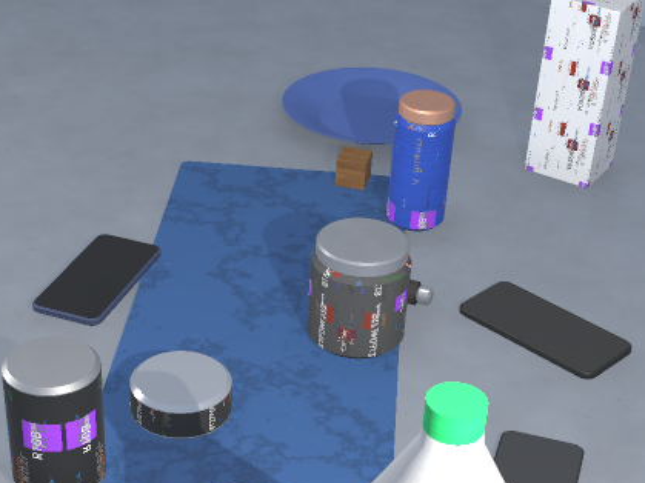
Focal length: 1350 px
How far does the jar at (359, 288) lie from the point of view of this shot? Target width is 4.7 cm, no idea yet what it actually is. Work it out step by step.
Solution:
True size ≈ 8.6 cm
Endpoints: (309, 285), (407, 291)
Size in pixels = √((407 − 309)² + (291 − 285)²) = 98 px
Distance from the camera = focal length × true size / size in pixels = 1350 × 8.6 / 98 = 118.5 cm
